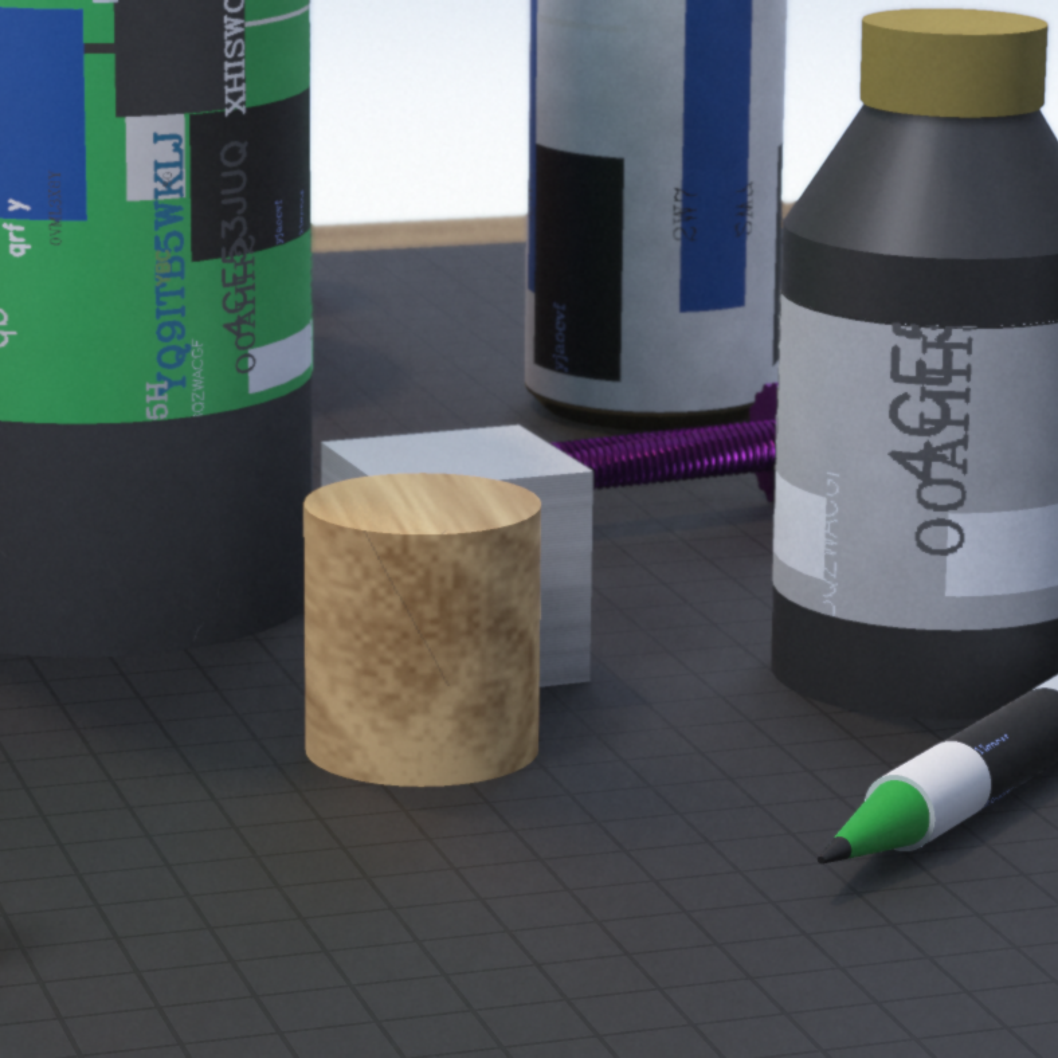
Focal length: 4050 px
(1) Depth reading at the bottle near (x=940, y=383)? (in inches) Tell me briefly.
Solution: Somewhere near 25 inches.
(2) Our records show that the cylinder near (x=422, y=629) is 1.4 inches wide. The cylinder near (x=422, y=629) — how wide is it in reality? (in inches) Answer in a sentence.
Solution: No need to estimate: it's 1.4 inches.
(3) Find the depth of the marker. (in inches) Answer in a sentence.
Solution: It's 23.8 inches away.
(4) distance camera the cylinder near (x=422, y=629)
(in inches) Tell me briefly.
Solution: Depth: 23.9 inches.
